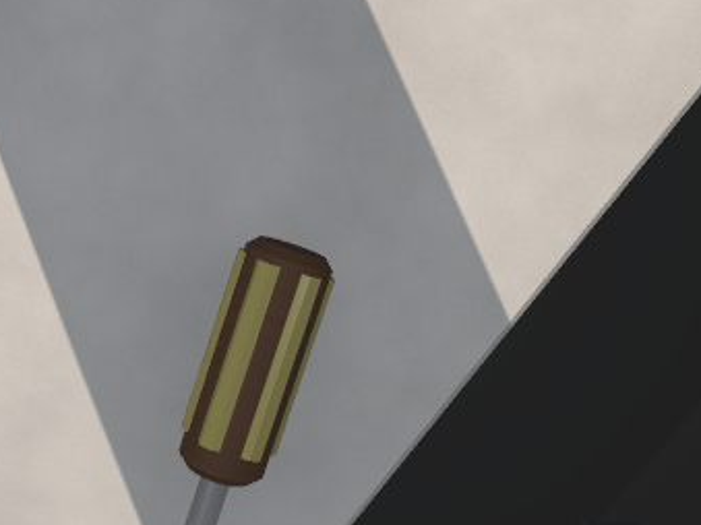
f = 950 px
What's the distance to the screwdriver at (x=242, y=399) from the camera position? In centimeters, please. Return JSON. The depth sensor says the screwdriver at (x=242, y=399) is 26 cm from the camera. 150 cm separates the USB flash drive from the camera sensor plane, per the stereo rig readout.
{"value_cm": 26}

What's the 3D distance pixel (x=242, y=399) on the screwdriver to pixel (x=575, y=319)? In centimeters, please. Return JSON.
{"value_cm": 99.5}

